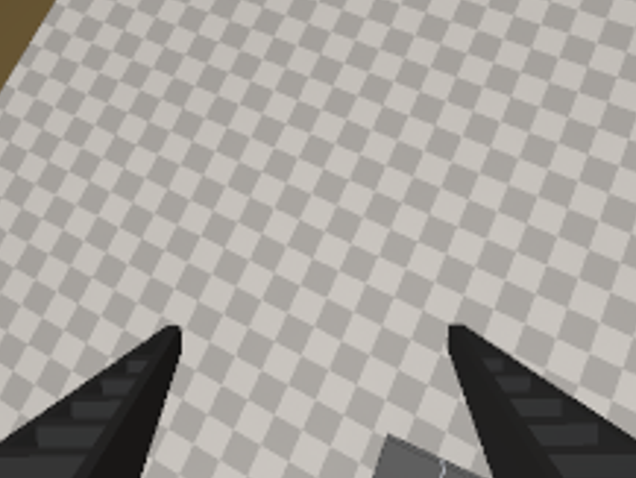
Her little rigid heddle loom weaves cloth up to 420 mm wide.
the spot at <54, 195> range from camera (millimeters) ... 212
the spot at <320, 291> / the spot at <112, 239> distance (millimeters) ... 74
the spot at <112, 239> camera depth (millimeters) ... 207
